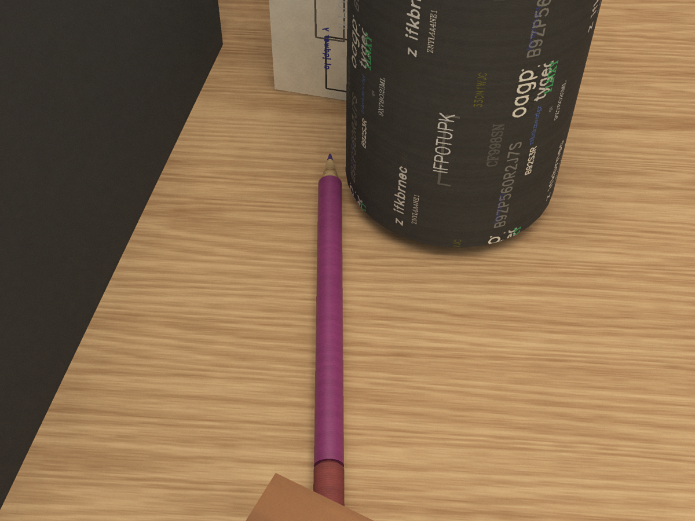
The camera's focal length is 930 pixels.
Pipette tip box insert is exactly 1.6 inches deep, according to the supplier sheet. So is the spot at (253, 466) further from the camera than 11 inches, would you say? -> no
